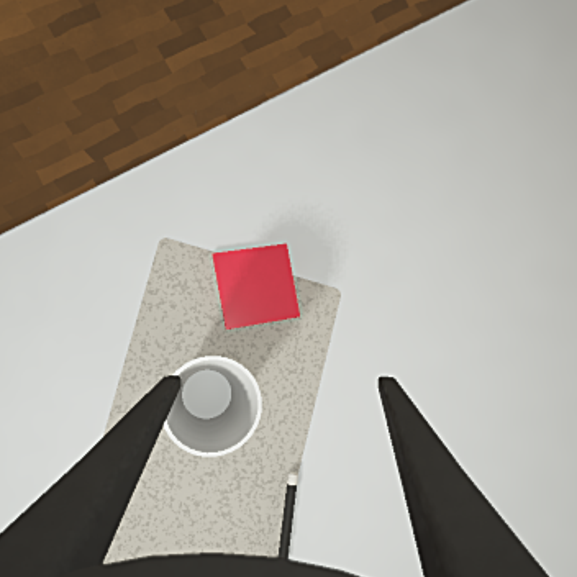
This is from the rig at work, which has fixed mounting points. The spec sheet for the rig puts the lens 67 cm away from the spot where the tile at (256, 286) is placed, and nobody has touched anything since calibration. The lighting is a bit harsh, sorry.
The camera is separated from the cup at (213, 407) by 64 cm.
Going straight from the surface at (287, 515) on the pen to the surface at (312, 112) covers 60 cm.
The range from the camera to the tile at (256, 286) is 67 cm.
